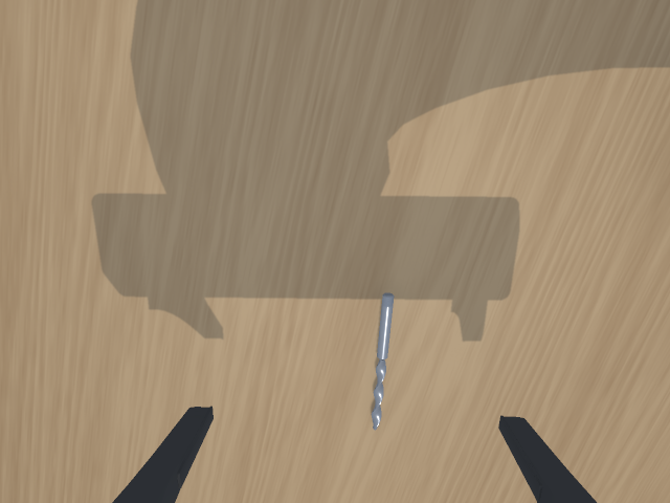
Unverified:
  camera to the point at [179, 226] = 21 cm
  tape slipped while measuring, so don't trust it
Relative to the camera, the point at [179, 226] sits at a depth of 16 cm.
